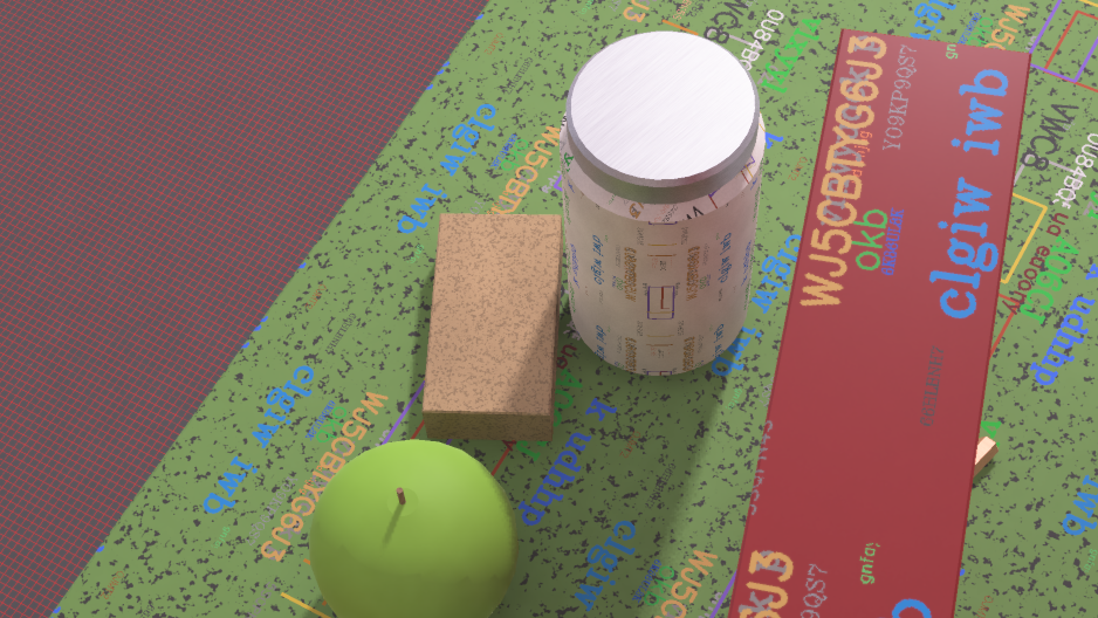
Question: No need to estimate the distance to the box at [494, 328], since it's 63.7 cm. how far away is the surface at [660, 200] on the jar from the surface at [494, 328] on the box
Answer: 10.4 cm.

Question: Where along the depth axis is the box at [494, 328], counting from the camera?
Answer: 63.7 cm.

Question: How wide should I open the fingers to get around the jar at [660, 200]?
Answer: 6.1 cm.

